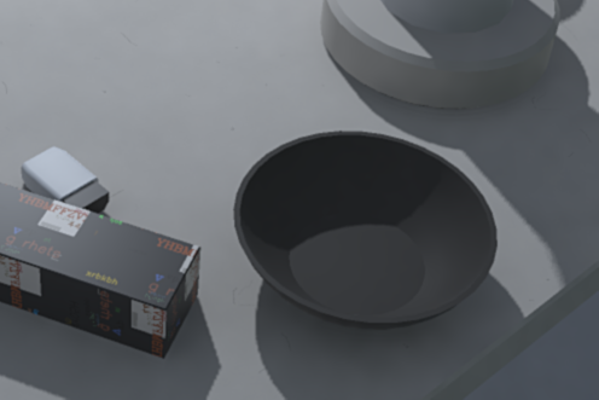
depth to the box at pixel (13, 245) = 23.1 inches
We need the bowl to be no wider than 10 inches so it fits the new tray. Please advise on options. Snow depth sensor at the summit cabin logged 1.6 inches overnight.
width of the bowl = 4.9 inches
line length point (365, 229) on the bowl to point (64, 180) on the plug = 6.1 inches
